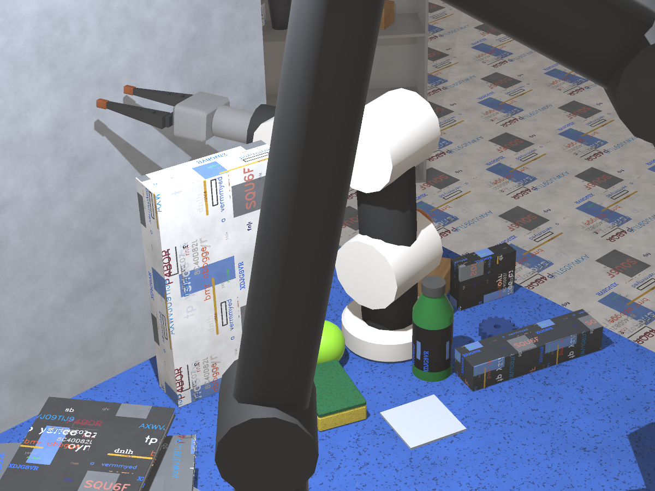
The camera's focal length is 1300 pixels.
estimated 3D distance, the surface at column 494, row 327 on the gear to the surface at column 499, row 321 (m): 0.01
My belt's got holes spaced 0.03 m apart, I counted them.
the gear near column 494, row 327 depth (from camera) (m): 1.75
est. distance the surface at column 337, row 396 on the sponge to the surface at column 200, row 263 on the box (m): 0.24
